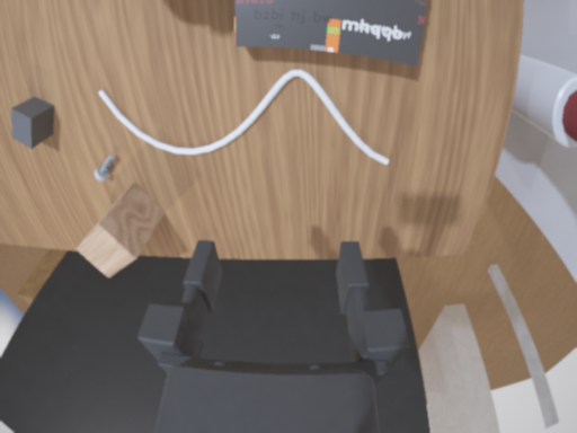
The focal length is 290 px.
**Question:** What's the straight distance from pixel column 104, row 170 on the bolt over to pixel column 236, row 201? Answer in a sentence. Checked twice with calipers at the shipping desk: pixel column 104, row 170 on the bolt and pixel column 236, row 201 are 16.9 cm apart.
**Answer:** It comes to 16.9 cm.

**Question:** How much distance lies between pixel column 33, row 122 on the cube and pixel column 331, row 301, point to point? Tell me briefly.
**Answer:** Straight line: 67.8 cm.

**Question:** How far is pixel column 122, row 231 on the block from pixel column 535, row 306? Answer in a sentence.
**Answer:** It comes to 287.5 cm.

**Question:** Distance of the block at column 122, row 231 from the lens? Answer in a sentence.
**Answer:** The depth is 27 cm.

